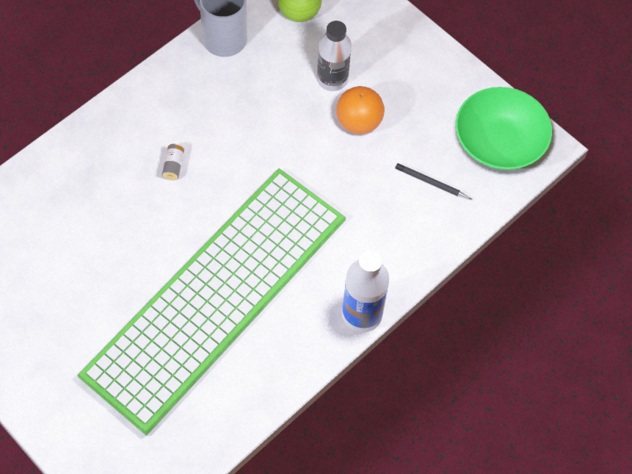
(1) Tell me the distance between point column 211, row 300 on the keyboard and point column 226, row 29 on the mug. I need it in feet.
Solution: ~1.4 ft
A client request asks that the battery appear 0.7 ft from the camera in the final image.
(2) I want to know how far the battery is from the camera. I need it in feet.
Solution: ~6.5 ft
